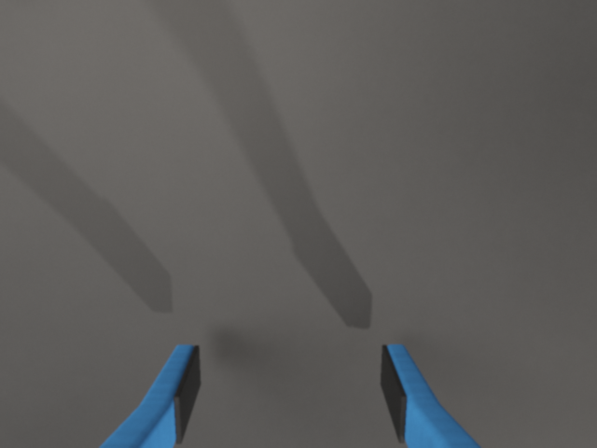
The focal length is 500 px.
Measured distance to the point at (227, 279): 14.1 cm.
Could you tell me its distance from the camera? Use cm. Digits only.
14.1

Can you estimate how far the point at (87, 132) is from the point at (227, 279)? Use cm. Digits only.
5.5

